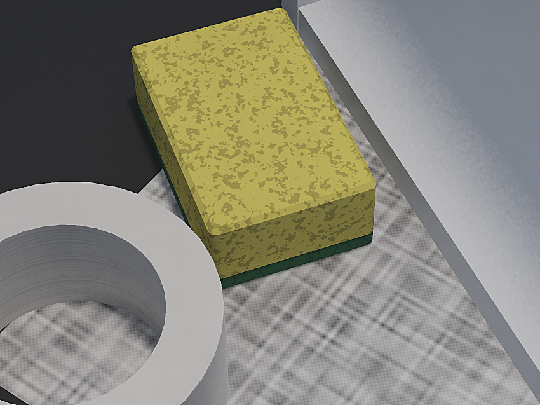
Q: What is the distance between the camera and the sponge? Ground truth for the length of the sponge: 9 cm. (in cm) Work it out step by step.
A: True size = 9.0 cm (as stated)
Endpoints: (207, 26), (306, 263)
Apparent size = sqrt((306 - 207)^2 + (263 - 26)^2) = 257 px
Focal length: about 1540 px
Depth = focal length * true size / apparent size = 1540 * 9.0 / 257 = 53.9 cm
